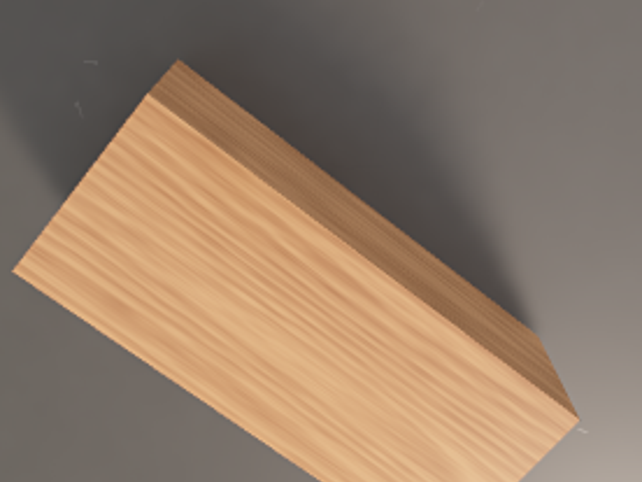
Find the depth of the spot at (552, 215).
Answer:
Roughly 0.206m
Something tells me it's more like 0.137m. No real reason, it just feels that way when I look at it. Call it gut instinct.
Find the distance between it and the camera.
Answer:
Roughly 0.206m
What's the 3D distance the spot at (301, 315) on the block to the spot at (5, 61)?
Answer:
Roughly 0.085m
